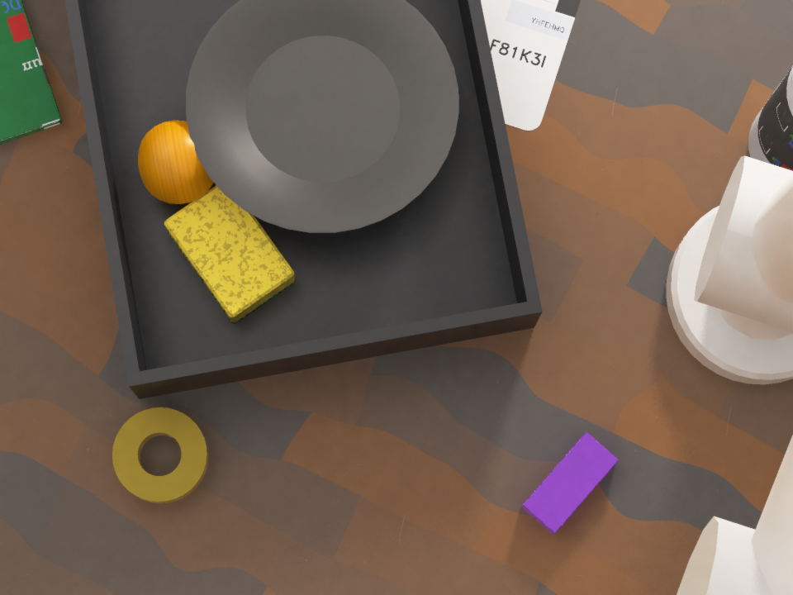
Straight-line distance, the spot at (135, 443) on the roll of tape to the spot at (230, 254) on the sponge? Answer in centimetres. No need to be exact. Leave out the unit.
16

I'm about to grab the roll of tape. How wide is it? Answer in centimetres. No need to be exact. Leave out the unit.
7

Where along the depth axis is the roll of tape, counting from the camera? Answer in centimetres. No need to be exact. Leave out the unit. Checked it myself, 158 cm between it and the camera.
158

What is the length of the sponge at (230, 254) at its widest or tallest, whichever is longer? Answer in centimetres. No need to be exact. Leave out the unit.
9

